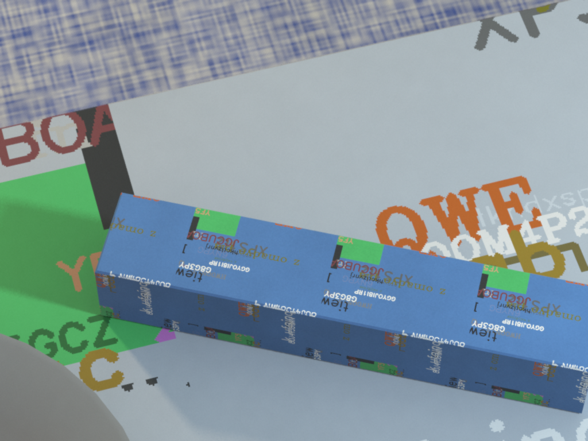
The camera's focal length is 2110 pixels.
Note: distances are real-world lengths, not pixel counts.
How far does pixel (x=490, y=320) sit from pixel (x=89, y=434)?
Pixel (x=89, y=434) and pixel (x=490, y=320) are 16.8 cm apart.
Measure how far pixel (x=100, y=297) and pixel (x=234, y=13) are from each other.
The distance from pixel (x=100, y=297) to pixel (x=234, y=13) is 98.5 cm.
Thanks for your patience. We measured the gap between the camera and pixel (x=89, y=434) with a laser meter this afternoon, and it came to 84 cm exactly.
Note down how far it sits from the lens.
The range from the camera to pixel (x=89, y=434) is 84 cm.
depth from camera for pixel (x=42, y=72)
The distance between the lens and pixel (x=42, y=72) is 179.8 cm.
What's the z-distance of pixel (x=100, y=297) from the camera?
Seen from the camera, pixel (x=100, y=297) lies at a depth of 87.6 cm.
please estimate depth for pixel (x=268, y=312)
Pixel (x=268, y=312) has a depth from the camera of 85.5 cm.
